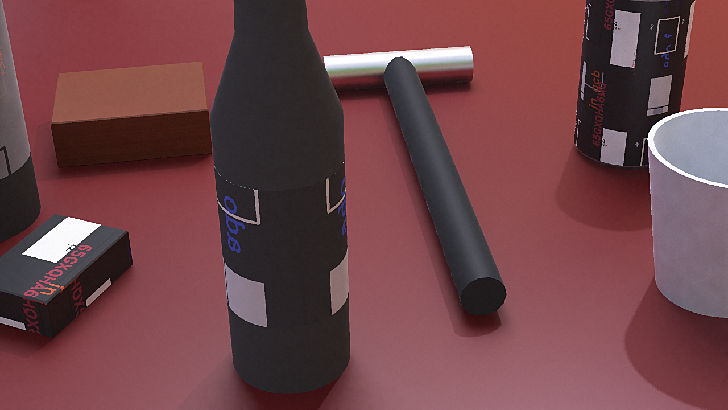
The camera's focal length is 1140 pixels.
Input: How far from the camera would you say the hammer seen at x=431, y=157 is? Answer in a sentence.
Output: In camera coordinates, the hammer seen at x=431, y=157 has a depth of 71.1 centimetres.
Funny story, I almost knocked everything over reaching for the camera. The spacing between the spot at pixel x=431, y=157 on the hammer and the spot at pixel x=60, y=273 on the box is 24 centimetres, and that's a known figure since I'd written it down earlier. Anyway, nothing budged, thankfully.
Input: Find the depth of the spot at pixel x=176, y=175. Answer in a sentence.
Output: The spot at pixel x=176, y=175 has a depth from the camera of 75.6 centimetres.
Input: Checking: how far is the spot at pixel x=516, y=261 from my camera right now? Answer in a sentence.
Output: The distance from the camera to the spot at pixel x=516, y=261 is 66.3 centimetres.
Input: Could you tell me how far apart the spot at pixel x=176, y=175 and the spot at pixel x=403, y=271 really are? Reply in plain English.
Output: Straight-line distance, the spot at pixel x=176, y=175 to the spot at pixel x=403, y=271: 18.7 centimetres.
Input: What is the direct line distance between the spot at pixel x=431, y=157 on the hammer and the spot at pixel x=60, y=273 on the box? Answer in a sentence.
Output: In the real scene, the spot at pixel x=431, y=157 on the hammer and the spot at pixel x=60, y=273 on the box are separated by 24 centimetres, point to point.
